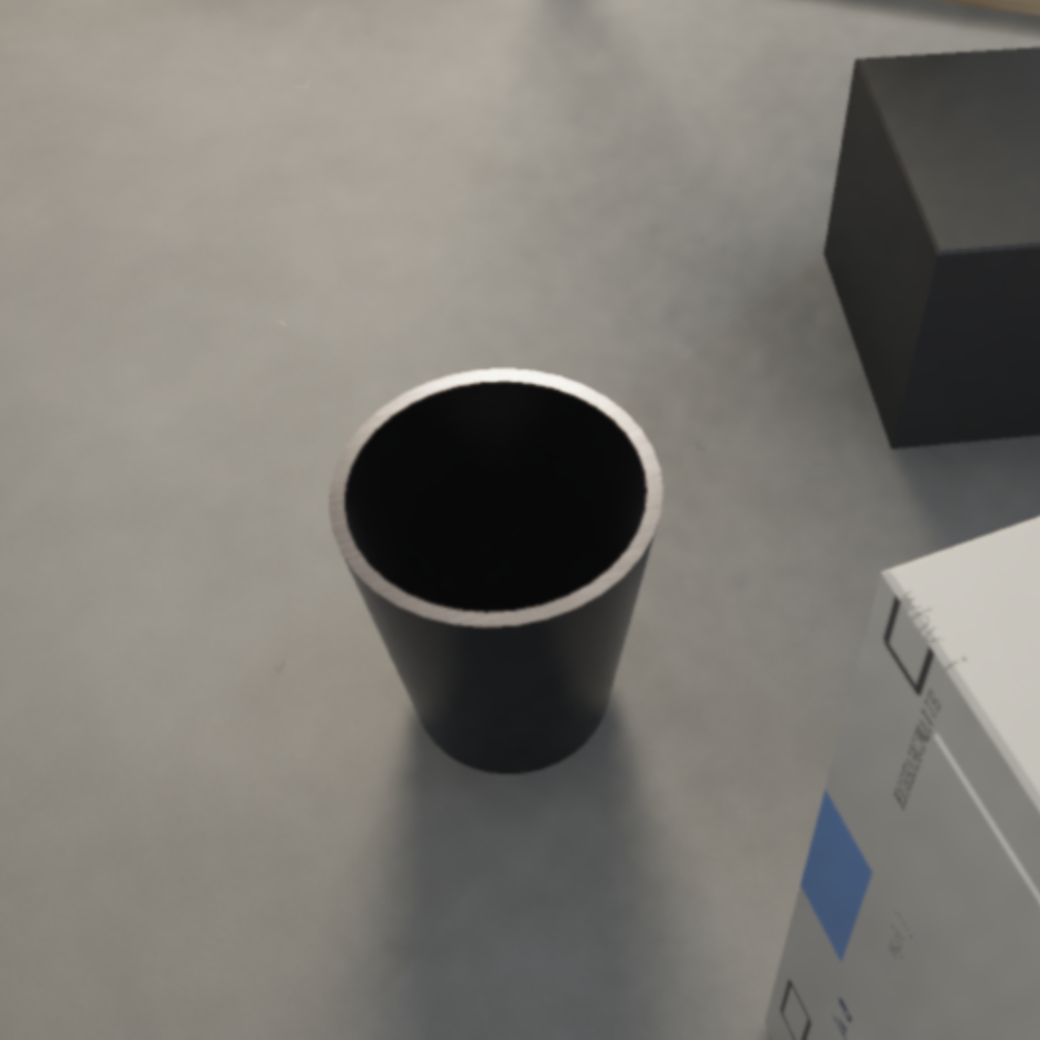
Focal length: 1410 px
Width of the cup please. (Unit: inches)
approximately 2.4 inches
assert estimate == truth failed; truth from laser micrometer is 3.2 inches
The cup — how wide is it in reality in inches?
3.2 inches
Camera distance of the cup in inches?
approximately 17.2 inches
